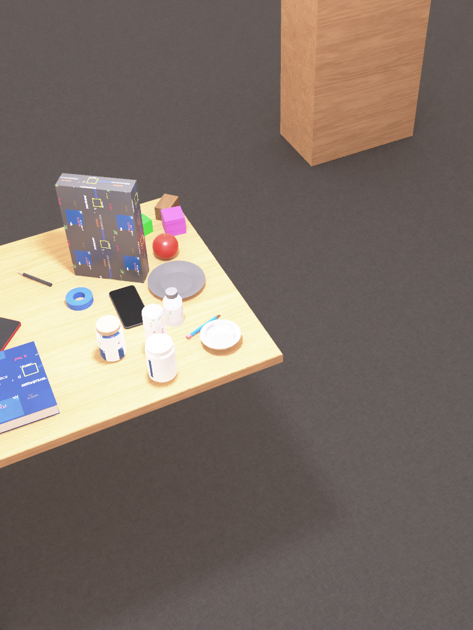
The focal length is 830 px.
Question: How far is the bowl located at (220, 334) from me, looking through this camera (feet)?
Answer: 6.9

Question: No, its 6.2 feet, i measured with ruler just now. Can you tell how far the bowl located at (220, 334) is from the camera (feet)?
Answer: 6.2

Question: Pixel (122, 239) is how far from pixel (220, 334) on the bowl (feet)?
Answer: 1.1

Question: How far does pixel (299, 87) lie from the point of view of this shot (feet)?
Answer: 11

